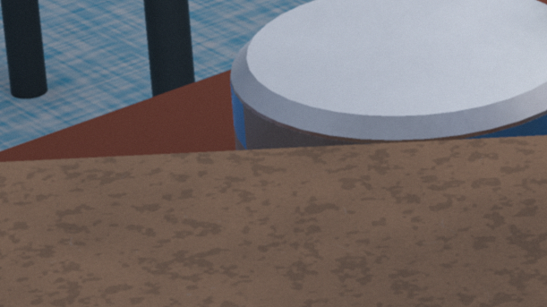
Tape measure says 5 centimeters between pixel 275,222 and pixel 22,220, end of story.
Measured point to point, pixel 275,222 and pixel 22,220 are 5 centimeters apart.
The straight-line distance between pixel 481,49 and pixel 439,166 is 9 centimeters.
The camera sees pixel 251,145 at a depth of 72 centimeters.
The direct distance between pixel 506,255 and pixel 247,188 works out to 6 centimeters.
